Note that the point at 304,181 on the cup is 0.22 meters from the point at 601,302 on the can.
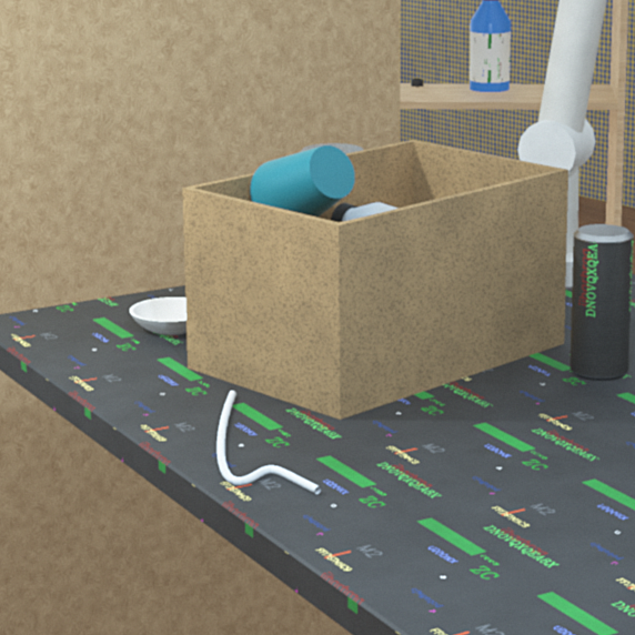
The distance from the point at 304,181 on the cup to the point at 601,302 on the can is 0.22 meters.
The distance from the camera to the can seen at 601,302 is 1.33 meters.
